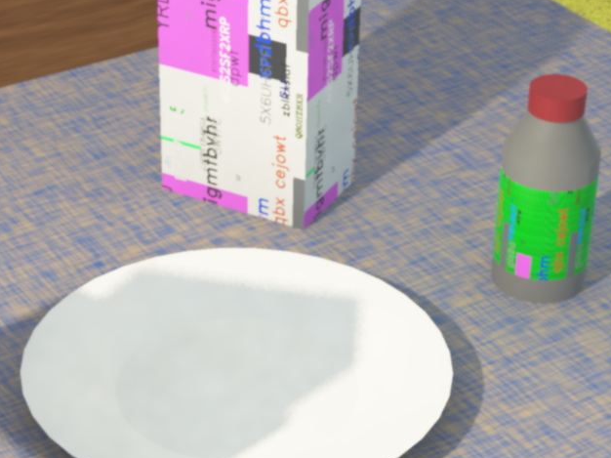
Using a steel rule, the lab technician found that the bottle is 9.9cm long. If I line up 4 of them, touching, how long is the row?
39.6cm
